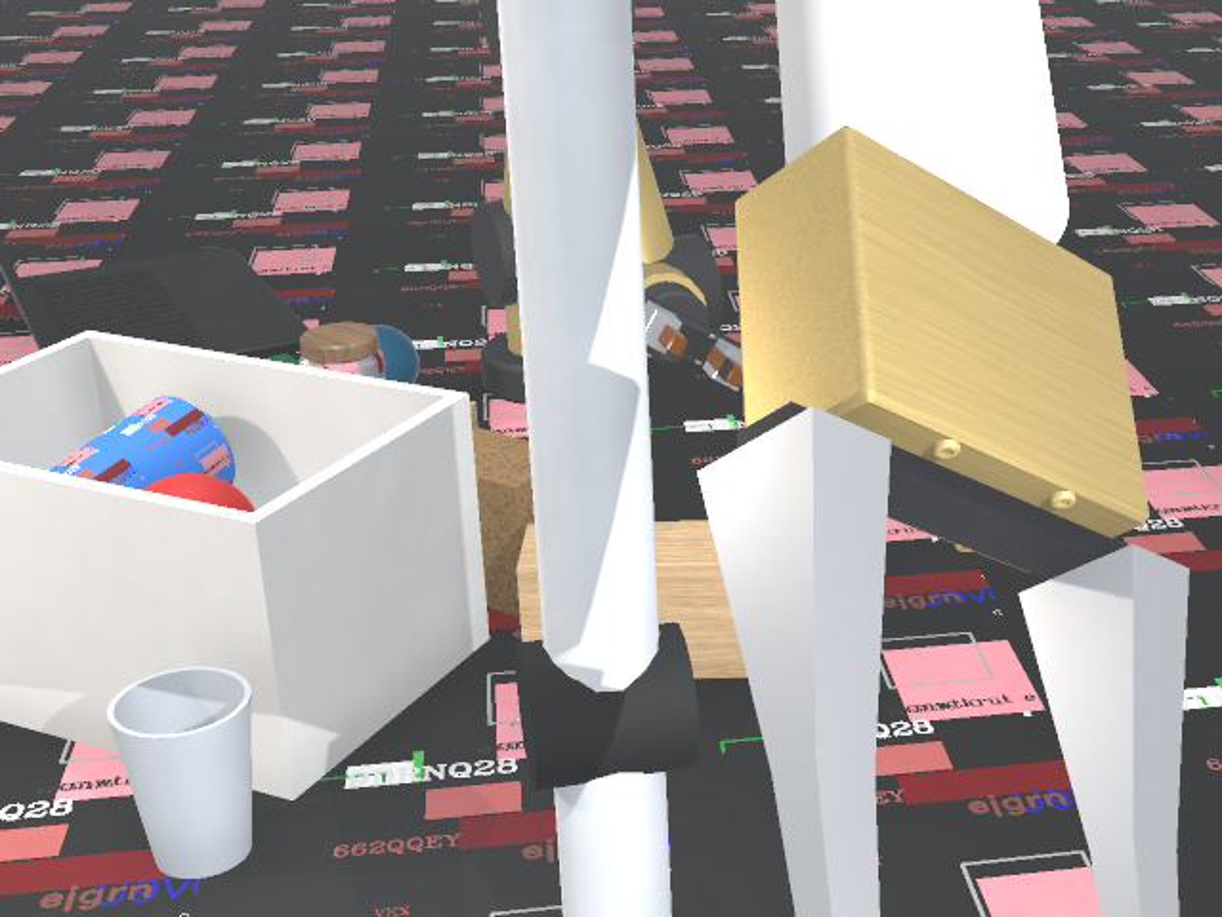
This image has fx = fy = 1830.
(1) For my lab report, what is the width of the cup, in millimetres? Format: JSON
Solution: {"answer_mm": 60}
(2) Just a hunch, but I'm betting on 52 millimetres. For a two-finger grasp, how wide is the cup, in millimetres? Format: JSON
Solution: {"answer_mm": 60}
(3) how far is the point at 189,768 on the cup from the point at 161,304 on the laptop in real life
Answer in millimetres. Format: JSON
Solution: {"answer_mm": 960}
